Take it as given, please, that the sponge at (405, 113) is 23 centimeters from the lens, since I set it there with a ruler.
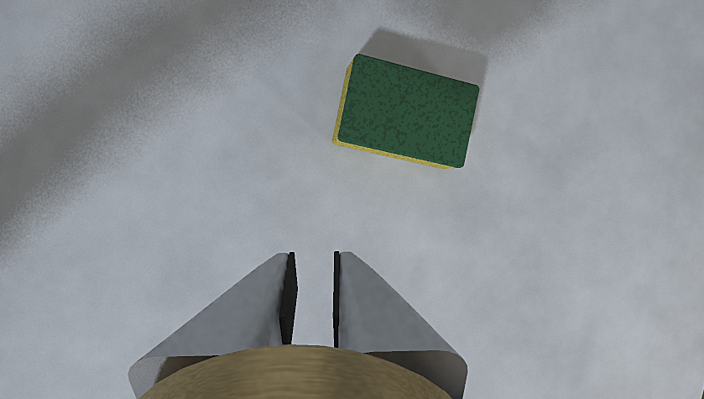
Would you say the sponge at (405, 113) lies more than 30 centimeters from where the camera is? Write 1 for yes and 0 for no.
0
